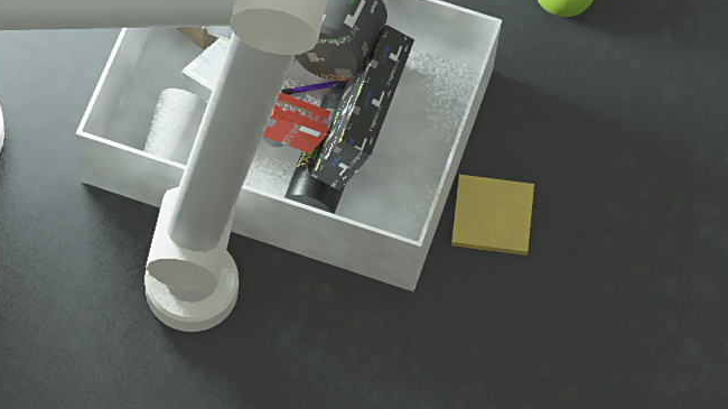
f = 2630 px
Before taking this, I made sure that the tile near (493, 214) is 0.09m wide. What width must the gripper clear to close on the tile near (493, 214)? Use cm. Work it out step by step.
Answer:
Physical size = 9.0 cm, as given
There's nothing to calculate: the width is 9.0 cm.
